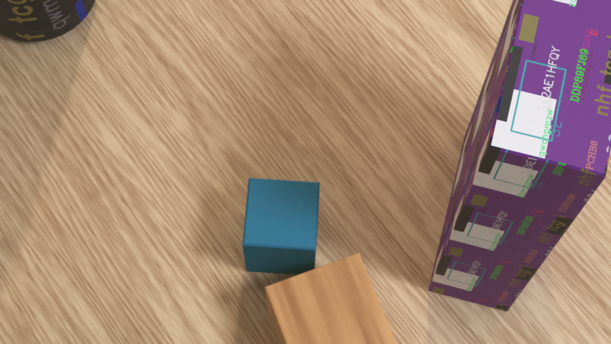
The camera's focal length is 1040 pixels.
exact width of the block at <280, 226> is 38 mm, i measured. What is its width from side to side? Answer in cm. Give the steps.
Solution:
Real span = 3.8 cm (as stated)
There's nothing to calculate: the width is 3.8 cm.
